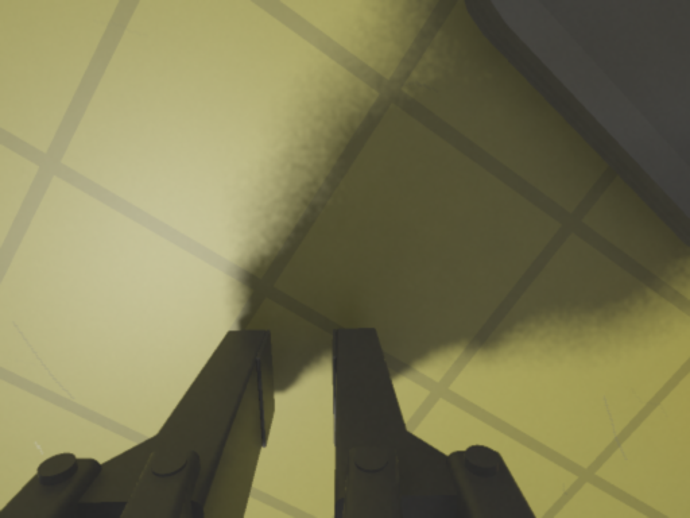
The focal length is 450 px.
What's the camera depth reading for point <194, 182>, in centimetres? 10.4cm
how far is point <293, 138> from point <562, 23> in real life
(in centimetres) 6.3cm
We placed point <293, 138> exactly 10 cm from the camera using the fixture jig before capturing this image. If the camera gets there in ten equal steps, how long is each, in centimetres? 1cm
